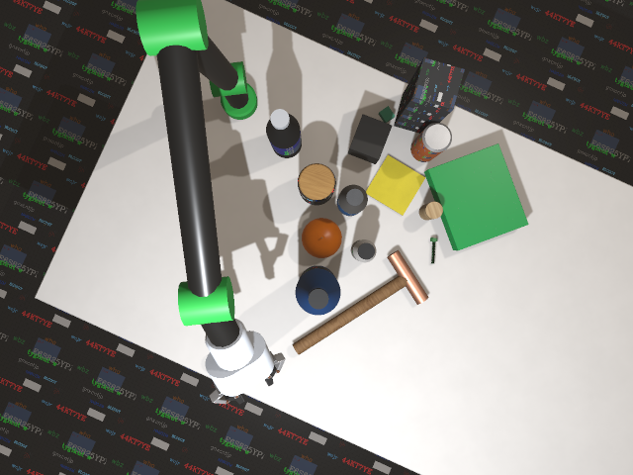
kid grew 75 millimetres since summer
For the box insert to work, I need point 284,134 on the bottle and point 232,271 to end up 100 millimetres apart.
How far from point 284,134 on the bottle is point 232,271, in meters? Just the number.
0.32
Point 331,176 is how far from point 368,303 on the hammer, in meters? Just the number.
0.264
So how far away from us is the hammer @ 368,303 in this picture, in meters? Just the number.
1.129
